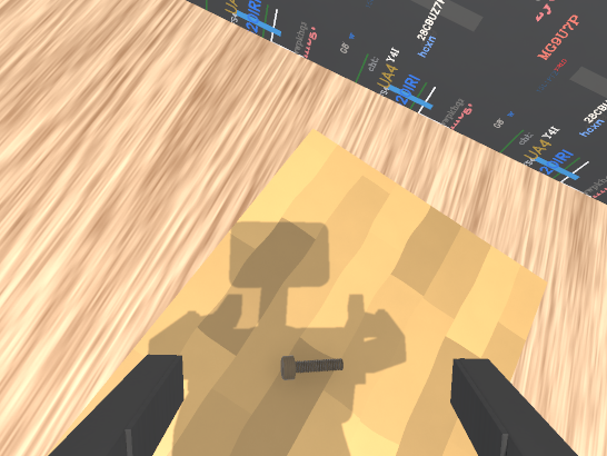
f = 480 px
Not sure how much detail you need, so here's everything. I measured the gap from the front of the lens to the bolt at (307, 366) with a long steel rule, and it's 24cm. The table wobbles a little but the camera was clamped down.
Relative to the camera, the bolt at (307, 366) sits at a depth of 24cm.
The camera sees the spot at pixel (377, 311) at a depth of 26.9cm.
